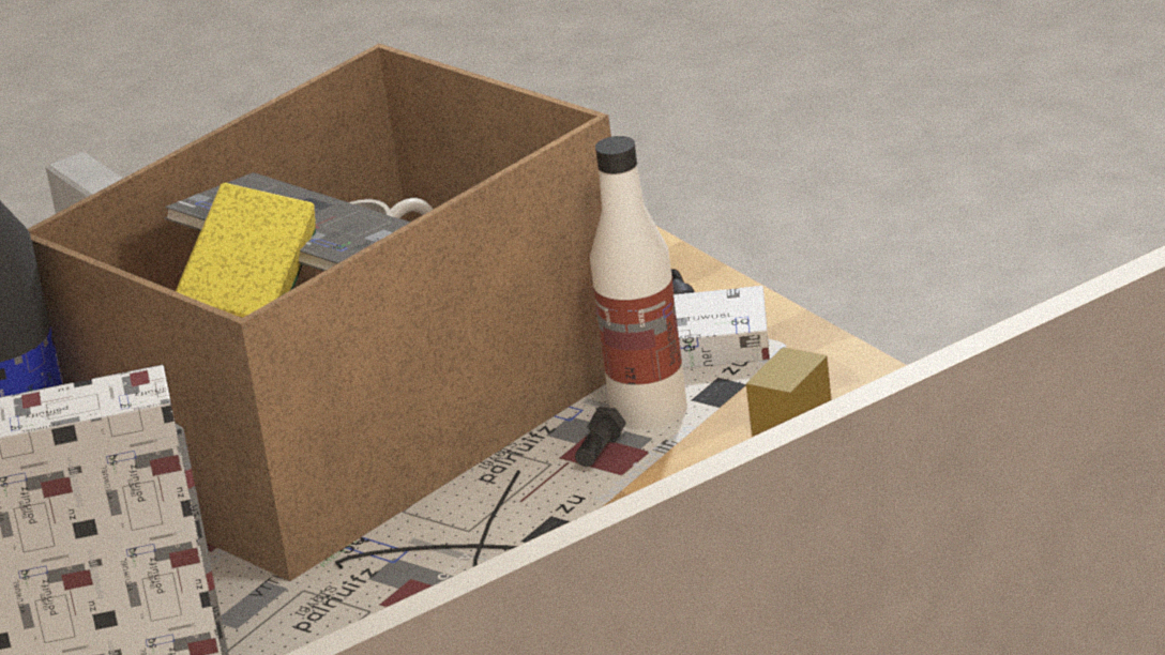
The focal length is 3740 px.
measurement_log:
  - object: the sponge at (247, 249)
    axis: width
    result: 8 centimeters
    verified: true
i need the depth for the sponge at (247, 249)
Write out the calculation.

Physical size ≈ 8.0 cm (your figure)
Opposite edges: (201, 230), (300, 270)
Apparent size = √((300 − 201)² + (270 − 230)²) = 107 px
Distance = focal length × physical size / apparent size = 3740 × 8.0 / 107 = 279.6 cm
